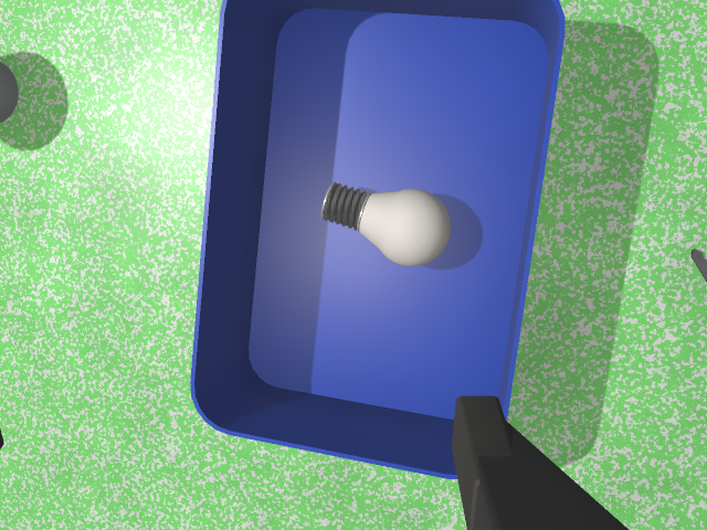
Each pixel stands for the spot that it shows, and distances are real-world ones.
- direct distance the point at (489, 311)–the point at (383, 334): 7 cm
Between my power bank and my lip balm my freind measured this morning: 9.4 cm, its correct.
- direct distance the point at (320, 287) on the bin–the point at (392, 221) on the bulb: 9 cm
